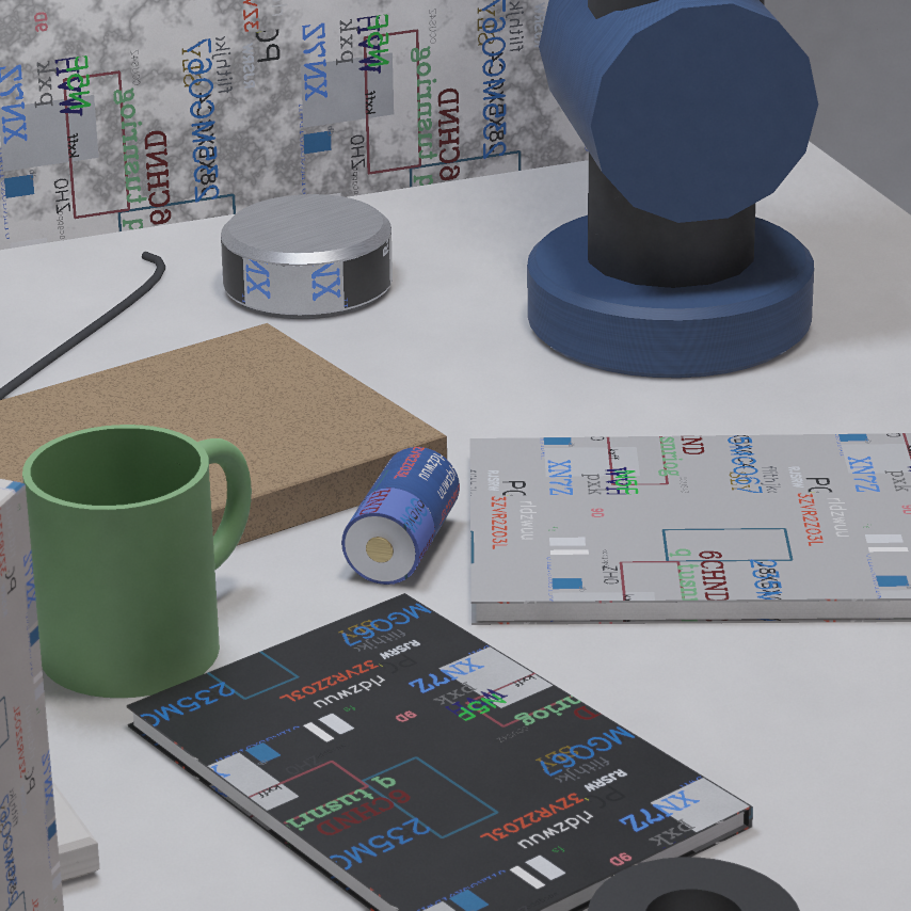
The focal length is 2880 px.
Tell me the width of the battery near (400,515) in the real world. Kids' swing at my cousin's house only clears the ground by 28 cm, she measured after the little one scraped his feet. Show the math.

Distance from the camera ≈ 116.7 cm
Opposite edges: (368, 494), (434, 537)
Size in the image = √((434 − 368)² + (537 − 494)²) = 79 px
Real size = distance from the camera × size in the image / focal length = 116.7 × 79 / 2880 = 3.2 cm
